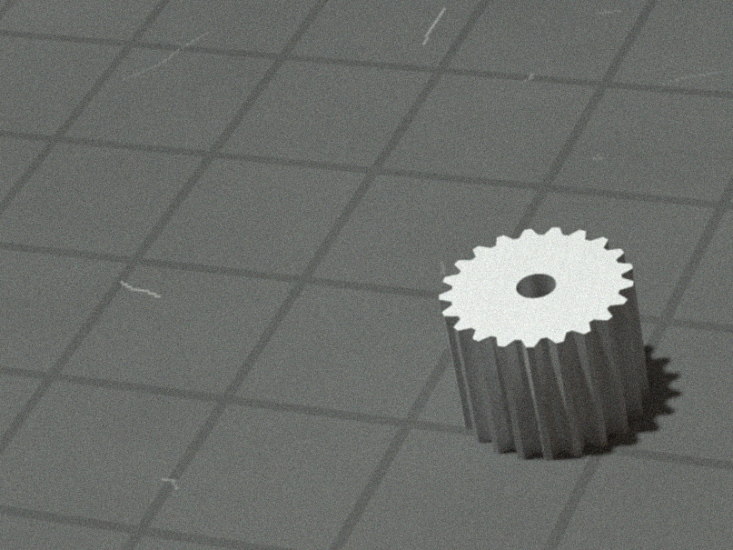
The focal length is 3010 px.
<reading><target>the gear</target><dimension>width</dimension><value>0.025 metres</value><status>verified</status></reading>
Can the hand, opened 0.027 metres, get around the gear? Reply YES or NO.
YES.

